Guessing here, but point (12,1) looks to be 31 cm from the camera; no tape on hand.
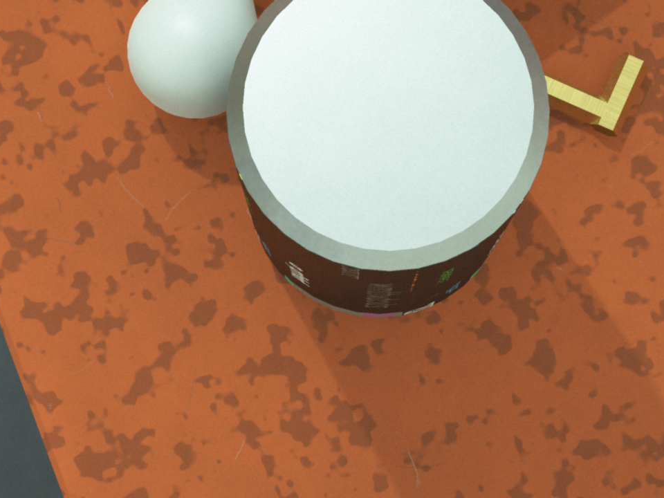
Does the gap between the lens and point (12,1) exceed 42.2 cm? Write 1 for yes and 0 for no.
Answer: 1
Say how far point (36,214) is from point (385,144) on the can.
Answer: About 14.7 cm.
